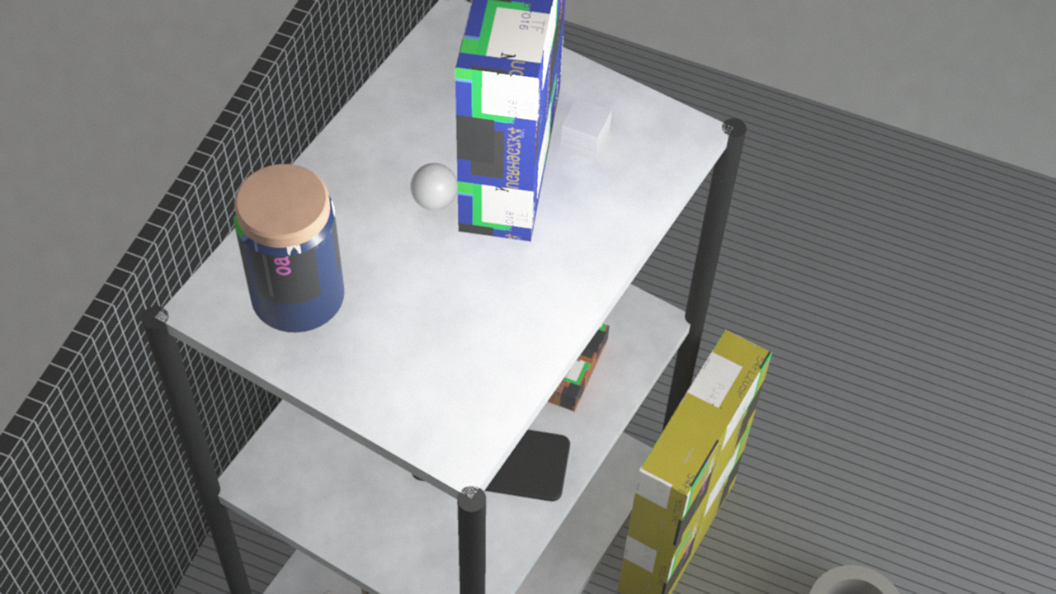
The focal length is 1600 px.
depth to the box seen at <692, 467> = 159.1cm.
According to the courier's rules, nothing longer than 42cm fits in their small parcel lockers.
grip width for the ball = 3.8cm.
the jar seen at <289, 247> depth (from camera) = 118.3cm.
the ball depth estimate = 131.9cm.
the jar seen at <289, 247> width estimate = 7.4cm.
